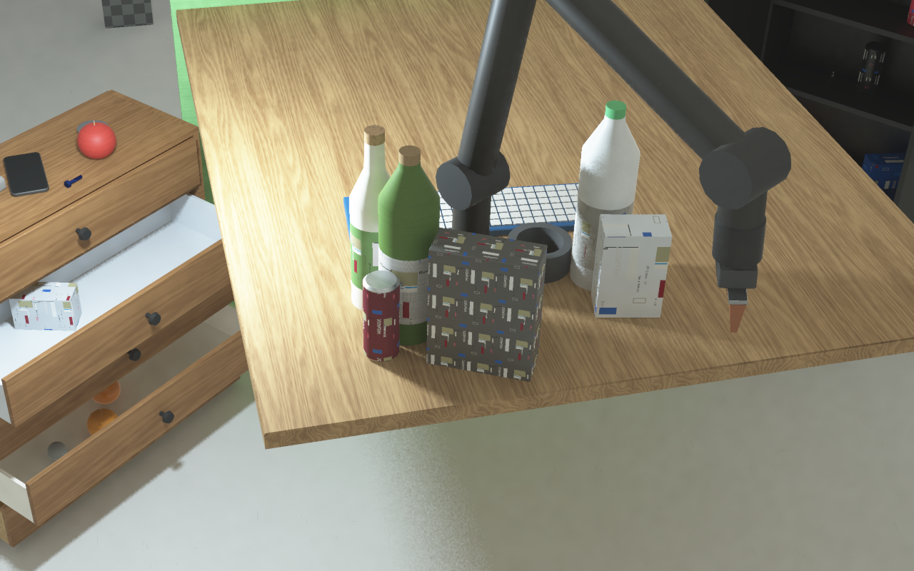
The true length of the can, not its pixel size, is 0.14 metres.
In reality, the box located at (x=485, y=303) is 0.16 metres wide.
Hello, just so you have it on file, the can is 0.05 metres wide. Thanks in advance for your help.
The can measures 0.05 metres across.
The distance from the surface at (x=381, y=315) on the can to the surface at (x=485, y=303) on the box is 0.15 metres.
